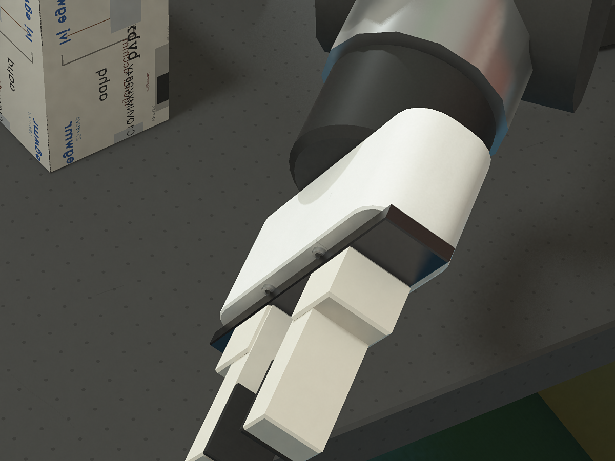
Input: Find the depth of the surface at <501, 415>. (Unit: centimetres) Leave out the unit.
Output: 186.9
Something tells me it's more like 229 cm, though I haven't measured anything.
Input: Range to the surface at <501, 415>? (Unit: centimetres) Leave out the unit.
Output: 186.9
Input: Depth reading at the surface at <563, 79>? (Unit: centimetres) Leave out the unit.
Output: 65.2
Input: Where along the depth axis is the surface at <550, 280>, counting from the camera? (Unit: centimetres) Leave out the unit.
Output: 87.9
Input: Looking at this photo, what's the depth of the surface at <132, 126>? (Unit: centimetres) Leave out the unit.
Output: 93.3
